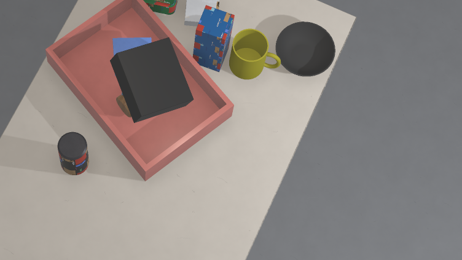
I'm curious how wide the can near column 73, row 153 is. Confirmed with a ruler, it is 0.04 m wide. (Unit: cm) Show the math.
True size ≈ 4.0 cm (from the question)
No estimate is needed, so the answer is 4.0 cm.
